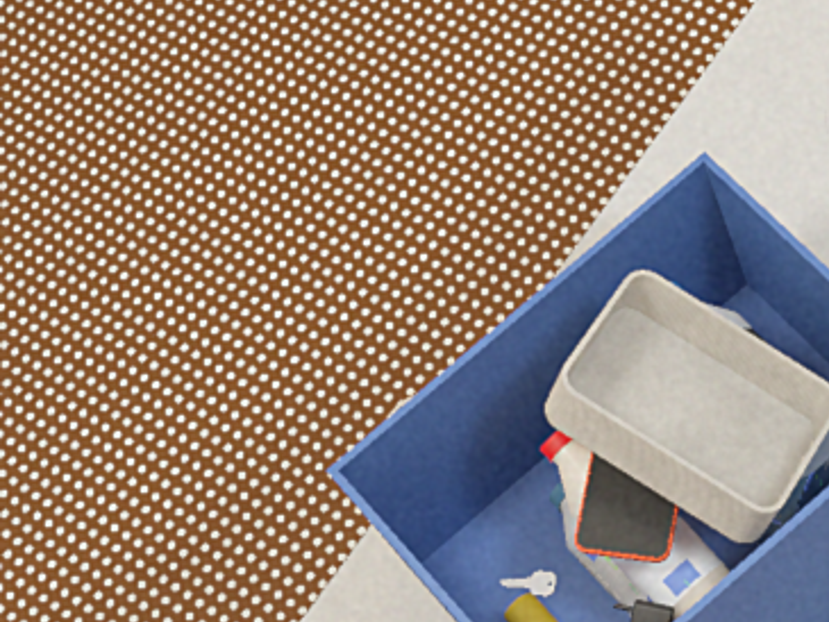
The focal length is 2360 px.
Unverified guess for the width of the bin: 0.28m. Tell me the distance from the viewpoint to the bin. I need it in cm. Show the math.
True size ≈ 20.2 cm
Edges: (584, 337), (801, 474)
Size in the image = √((801 − 584)² + (474 − 337)²) = 257 px
Depth = focal length × true size ÷ size in the image = 2360 × 20.2 ÷ 257 = 185.5 cm
